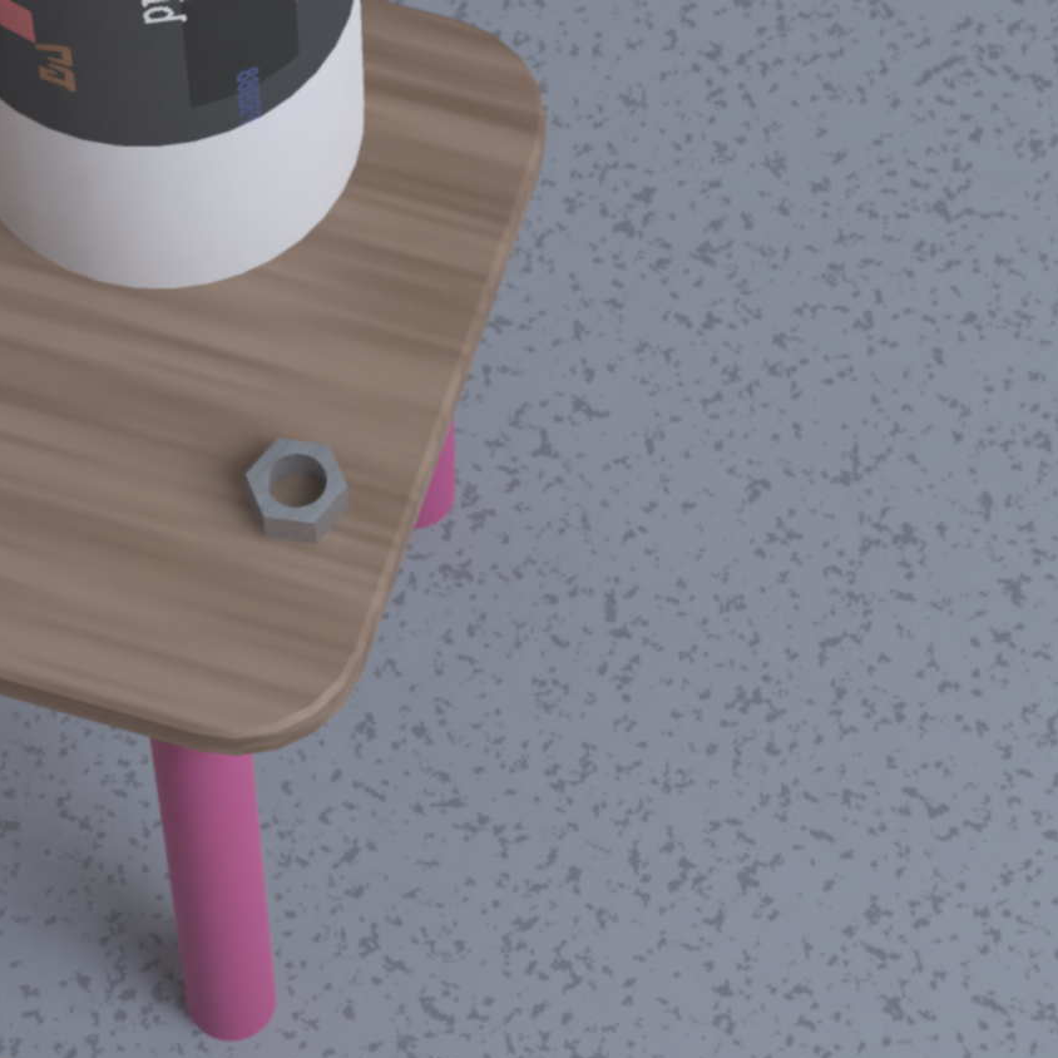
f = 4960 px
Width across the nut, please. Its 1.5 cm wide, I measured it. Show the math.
Physical size = 1.5 cm (from the question)
No estimate is needed, so the answer is 1.5 cm.
